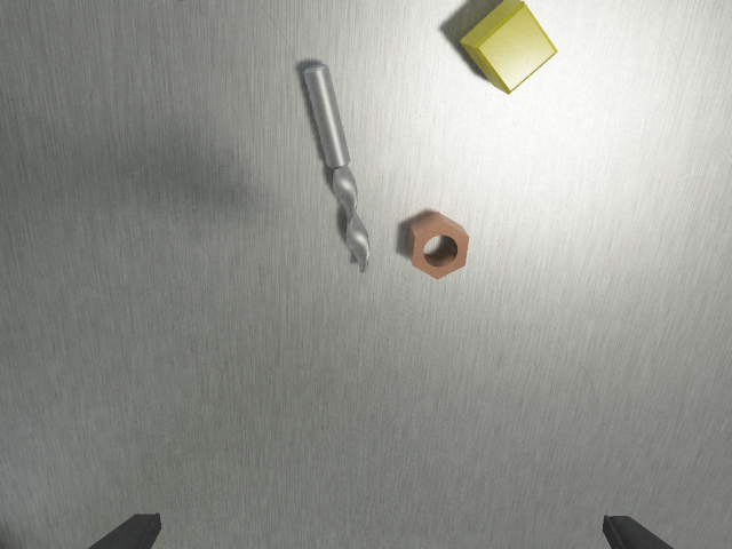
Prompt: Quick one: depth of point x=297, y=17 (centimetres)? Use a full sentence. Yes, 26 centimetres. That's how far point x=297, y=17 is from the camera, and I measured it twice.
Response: The scene depth at point x=297, y=17 is 26 centimetres.

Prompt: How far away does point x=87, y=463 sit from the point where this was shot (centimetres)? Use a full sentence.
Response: The distance between the lens and point x=87, y=463 is 35.5 centimetres.

